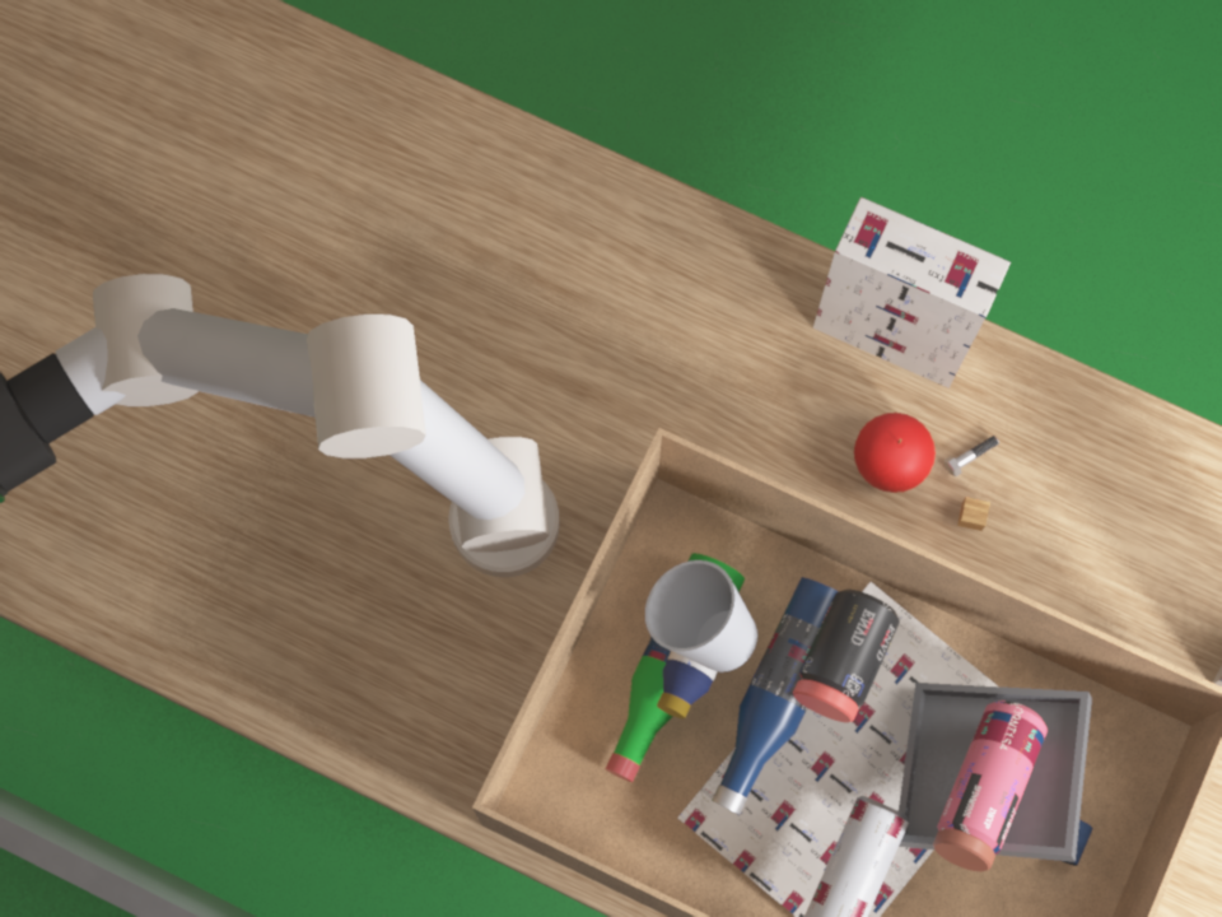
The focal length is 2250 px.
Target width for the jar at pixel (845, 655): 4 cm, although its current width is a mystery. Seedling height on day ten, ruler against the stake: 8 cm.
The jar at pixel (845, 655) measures 6 cm across.
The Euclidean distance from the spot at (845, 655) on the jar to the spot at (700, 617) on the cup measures 15 cm.
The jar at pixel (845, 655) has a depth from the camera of 207 cm.
